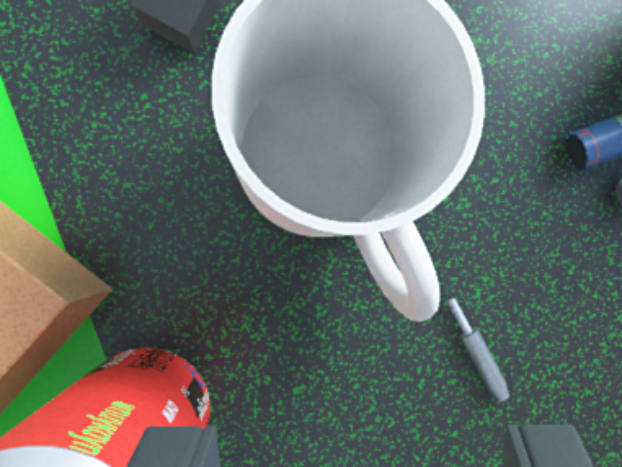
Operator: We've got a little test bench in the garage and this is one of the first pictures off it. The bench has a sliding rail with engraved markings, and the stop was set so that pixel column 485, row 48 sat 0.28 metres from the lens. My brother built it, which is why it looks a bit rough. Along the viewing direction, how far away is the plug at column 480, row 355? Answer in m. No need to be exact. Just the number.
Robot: 0.27
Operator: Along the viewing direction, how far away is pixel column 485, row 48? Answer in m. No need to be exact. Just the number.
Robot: 0.28
